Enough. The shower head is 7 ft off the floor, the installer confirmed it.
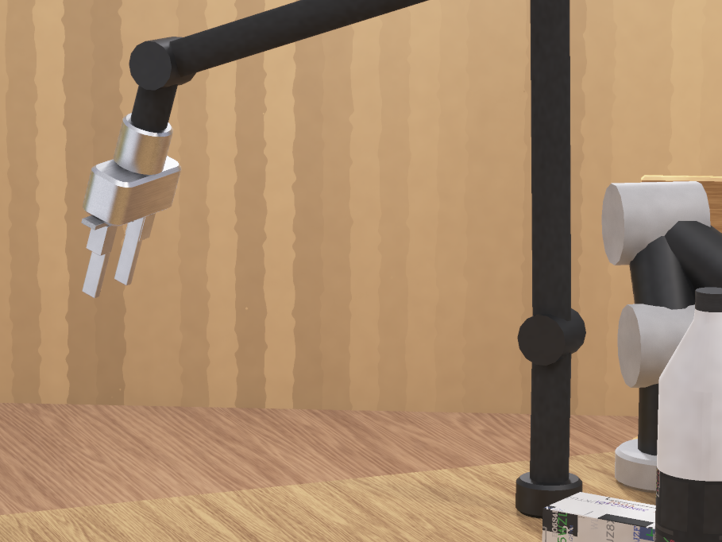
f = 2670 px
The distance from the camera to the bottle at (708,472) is 7.4 ft.
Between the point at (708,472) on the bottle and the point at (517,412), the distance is 12.4 ft.
